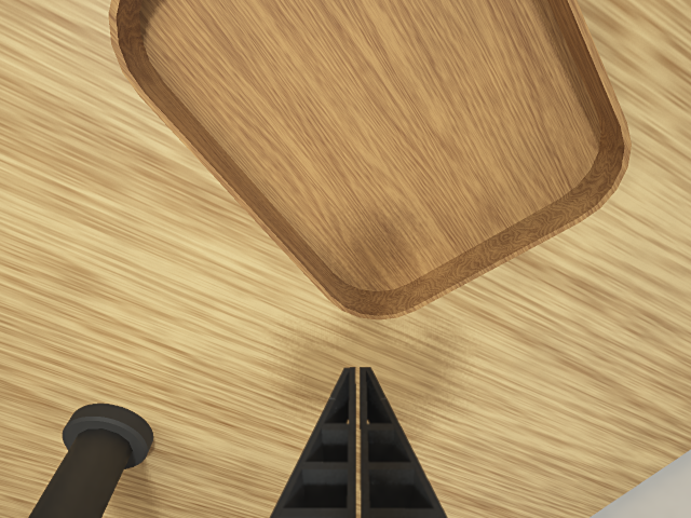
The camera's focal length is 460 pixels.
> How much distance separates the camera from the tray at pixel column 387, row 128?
around 33 centimeters
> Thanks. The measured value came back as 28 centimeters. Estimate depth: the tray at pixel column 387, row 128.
28 centimeters
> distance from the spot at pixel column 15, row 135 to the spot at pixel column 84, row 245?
around 8.1 centimeters
